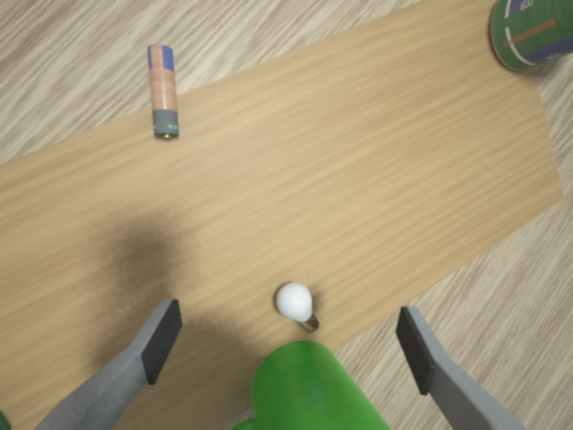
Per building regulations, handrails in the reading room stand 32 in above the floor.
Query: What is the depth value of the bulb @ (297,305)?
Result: 7.5 in
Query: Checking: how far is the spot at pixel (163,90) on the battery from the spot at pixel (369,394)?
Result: 11 in
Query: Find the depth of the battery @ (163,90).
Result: 6.5 in
